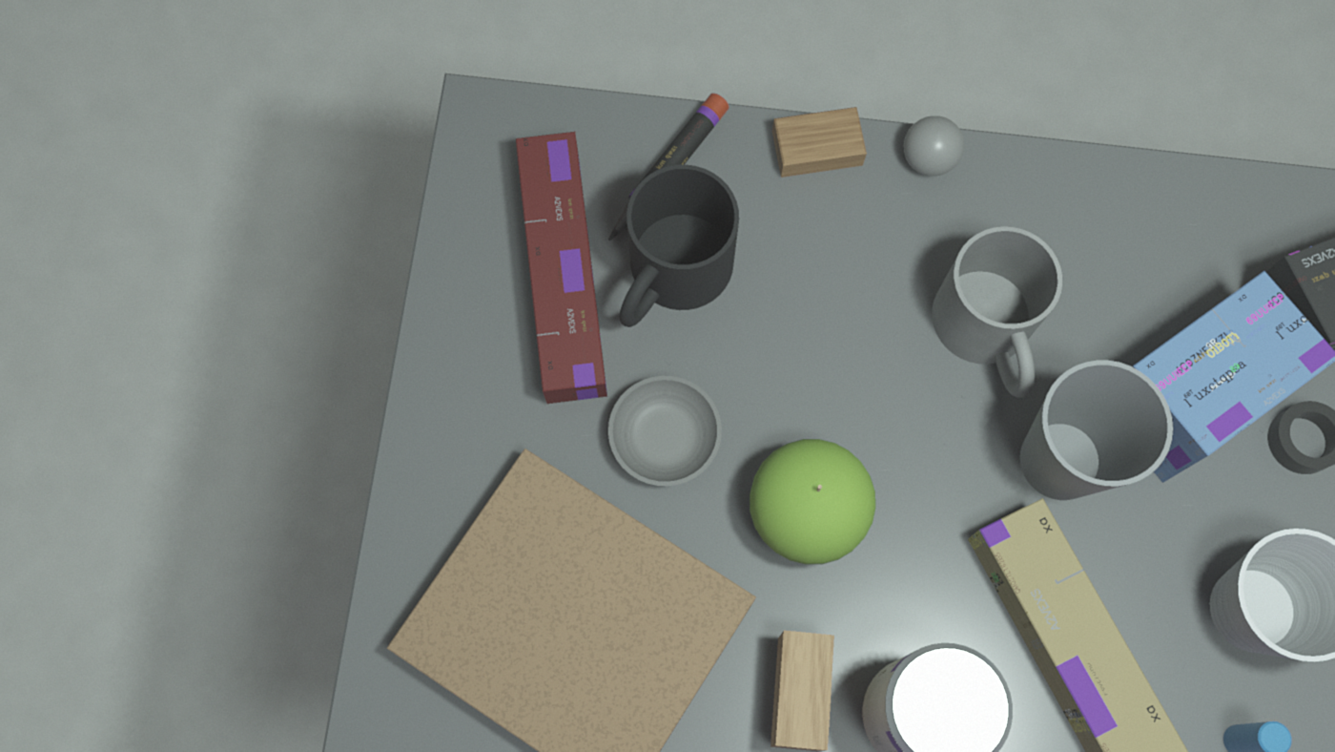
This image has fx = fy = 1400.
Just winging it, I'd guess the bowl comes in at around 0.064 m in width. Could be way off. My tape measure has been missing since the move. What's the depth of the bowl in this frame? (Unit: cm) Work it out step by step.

Real size ~ 7.7 cm
Edge pixels: (608, 430), (721, 430)
Apparent size = 721 - 608 = 113 px
Depth = focal length * real size / apparent size = 1400 * 7.7 / 113 = 95.4 cm
